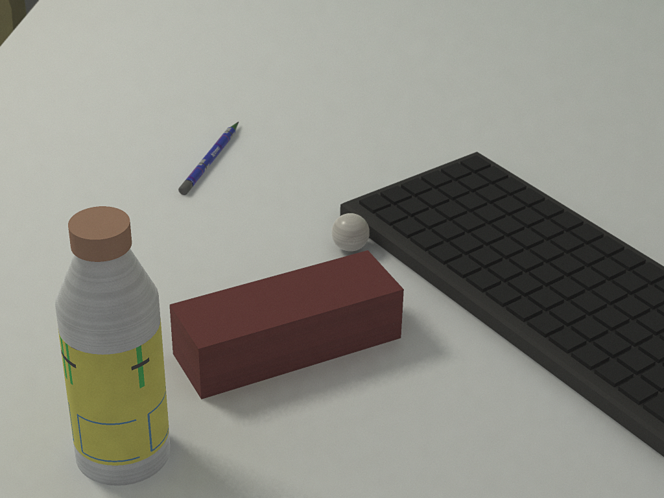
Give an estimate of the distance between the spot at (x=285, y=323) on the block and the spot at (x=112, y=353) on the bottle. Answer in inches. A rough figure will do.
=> 5
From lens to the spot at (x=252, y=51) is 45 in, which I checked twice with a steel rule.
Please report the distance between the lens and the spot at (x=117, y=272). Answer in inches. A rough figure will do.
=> 25
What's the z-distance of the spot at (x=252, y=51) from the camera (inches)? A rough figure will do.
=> 45
